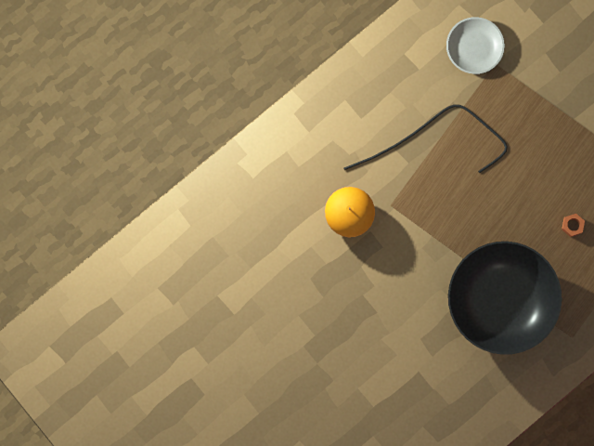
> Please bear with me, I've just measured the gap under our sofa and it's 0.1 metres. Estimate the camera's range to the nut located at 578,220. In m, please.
2.6 metres
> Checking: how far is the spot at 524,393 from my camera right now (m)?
2.6 metres
